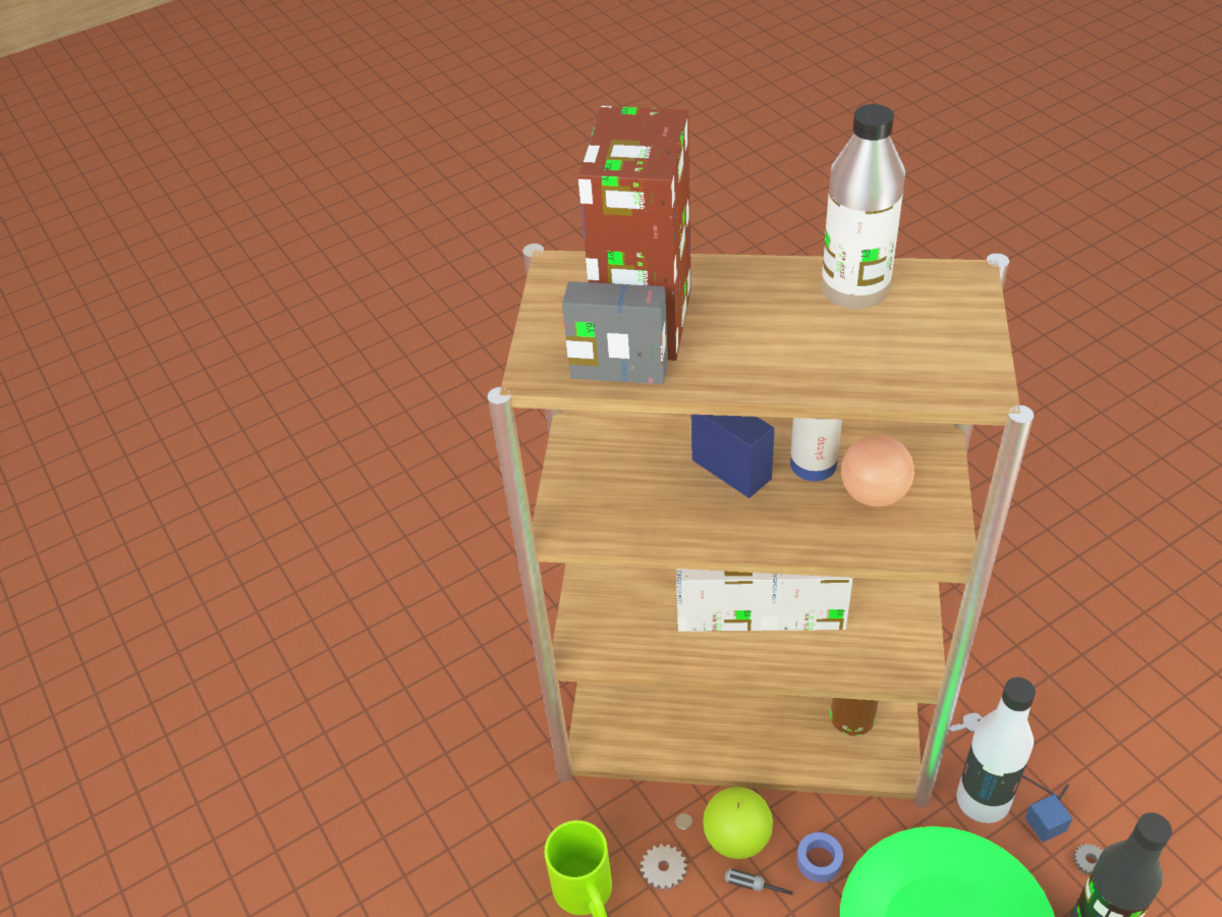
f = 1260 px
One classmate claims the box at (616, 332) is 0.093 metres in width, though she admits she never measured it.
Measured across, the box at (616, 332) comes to 0.08 metres.
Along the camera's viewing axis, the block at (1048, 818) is 1.389 metres out.
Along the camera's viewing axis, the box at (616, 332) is 0.99 metres out.
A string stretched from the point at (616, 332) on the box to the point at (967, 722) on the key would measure 0.784 metres.
